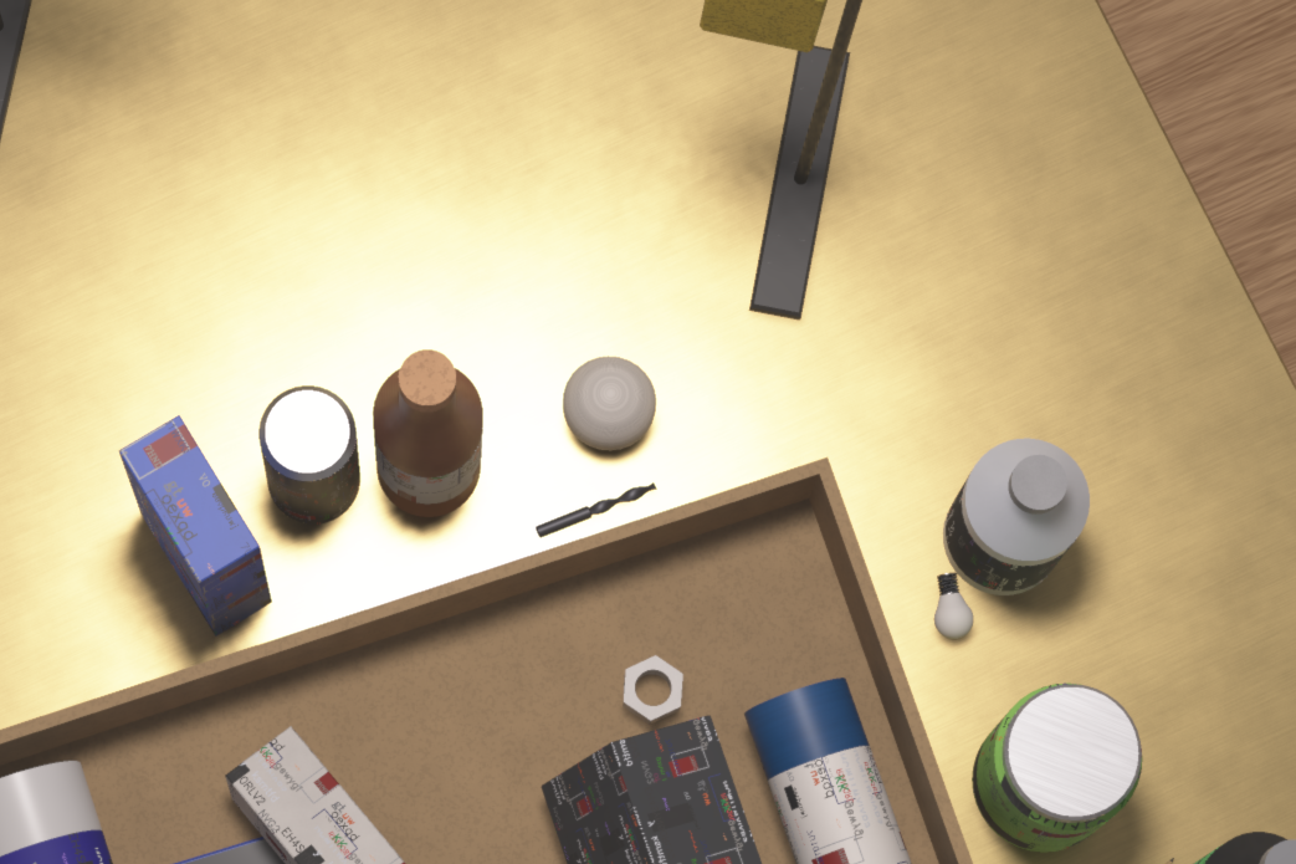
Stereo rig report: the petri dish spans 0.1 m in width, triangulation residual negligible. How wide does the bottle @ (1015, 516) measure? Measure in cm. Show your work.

Distance from the camera ≈ 241.8 cm
Edge pixels: (964, 483), (1067, 551)
Apparent size = √((1067 - 964)² + (551 - 483)²) = 123 px
Focal length ≈ 4460 px
Actual size = distance from the camera · apparent size / focal length = 241.8 · 123 / 4460 = 6.7 cm
